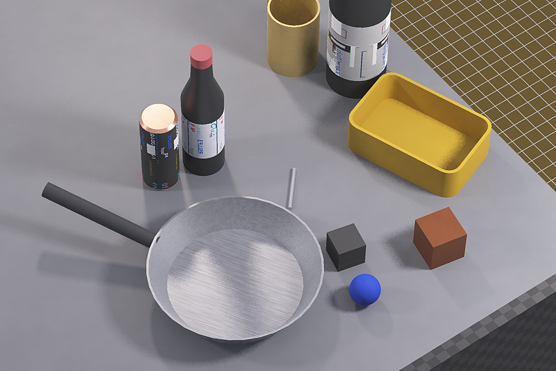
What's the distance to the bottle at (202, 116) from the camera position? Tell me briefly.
The depth of the bottle at (202, 116) is 3.08 metres.
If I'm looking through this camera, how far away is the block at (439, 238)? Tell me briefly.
The depth of the block at (439, 238) is 3.06 metres.
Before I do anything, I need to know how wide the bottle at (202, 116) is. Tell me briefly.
Edge to edge, the bottle at (202, 116) spans 0.06 metres.
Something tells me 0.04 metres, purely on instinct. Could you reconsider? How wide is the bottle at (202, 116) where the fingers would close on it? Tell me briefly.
For the bottle at (202, 116), the width is 0.06 metres.
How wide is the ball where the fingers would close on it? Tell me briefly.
Width-wise, the ball comes in at 0.04 metres.
